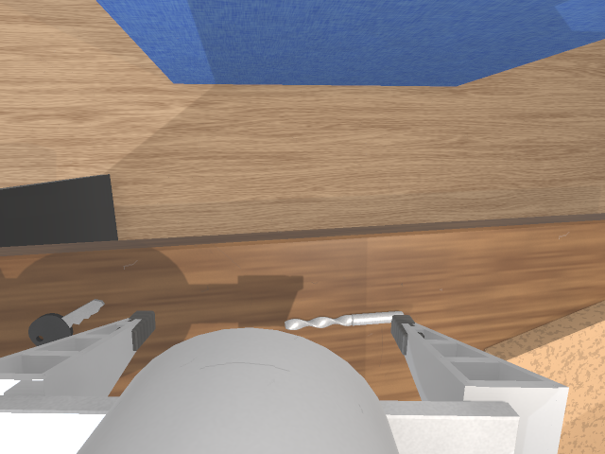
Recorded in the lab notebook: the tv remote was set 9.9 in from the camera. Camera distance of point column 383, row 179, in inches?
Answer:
Seen from the camera, point column 383, row 179 lies at a depth of 47.1 in.
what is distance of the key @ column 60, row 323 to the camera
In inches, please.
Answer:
The key @ column 60, row 323 has a depth from the camera of 8.6 in.
